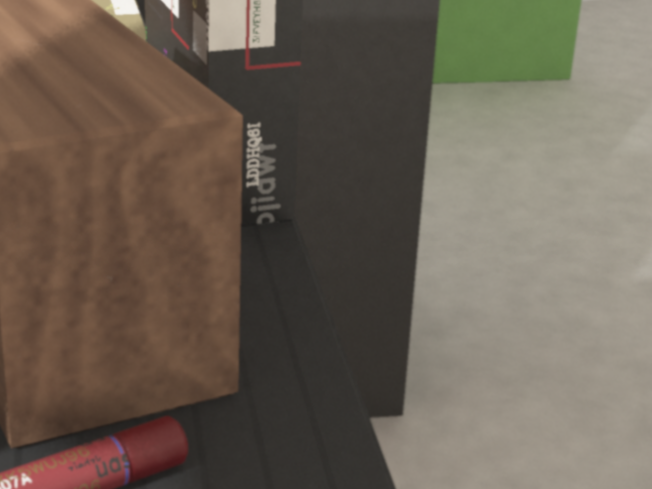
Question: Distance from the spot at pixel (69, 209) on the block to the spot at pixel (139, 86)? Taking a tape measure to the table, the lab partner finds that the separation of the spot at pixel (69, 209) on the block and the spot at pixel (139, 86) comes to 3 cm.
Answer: 3 cm.

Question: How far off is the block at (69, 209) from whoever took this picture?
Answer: About 20 cm.

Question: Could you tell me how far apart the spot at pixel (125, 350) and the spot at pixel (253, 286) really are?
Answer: About 6.1 cm.

